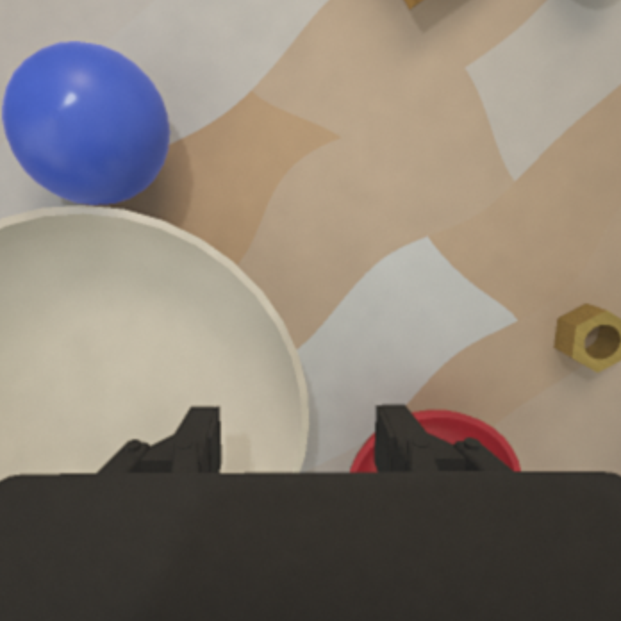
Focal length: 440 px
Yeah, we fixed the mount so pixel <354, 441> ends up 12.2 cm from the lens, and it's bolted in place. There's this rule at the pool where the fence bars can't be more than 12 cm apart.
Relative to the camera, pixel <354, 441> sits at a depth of 12.2 cm.
